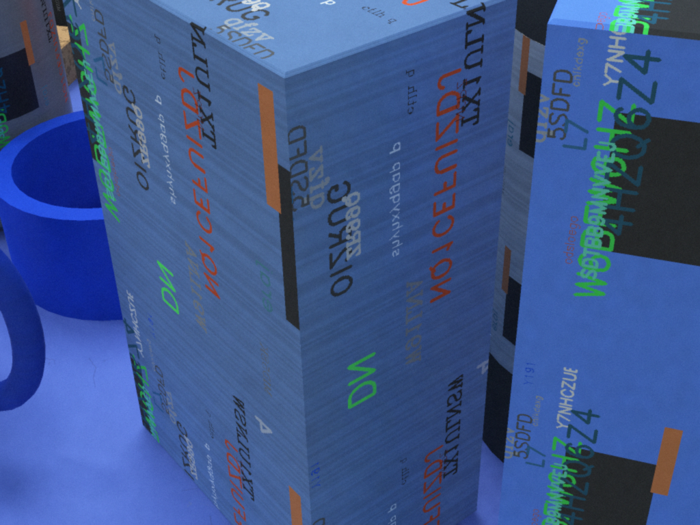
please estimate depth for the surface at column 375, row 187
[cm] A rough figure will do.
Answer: 23 cm.
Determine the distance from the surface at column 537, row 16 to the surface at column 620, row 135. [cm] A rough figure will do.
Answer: 8 cm.
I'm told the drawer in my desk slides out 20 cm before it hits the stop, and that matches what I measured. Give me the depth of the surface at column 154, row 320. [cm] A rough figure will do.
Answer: 31 cm.
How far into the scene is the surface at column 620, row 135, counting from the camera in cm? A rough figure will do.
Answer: 18 cm.
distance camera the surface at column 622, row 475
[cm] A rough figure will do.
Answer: 23 cm.
